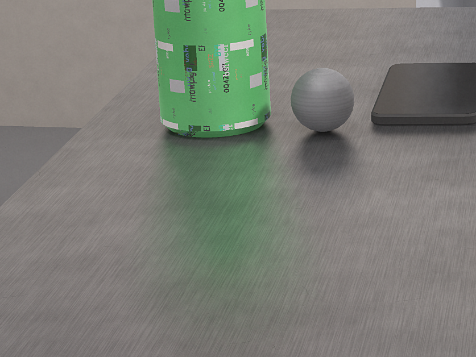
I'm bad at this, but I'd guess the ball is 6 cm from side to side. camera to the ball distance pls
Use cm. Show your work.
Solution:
Real span ≈ 4.4 cm
Edges: (300, 77), (345, 122)
Span in pixels = √((345 − 300)² + (122 − 77)²) = 64 px
Focal length ≈ 1650 px
Depth = focal length × real span ÷ span in pixels = 1650 × 4.4 ÷ 64 = 113.4 cm
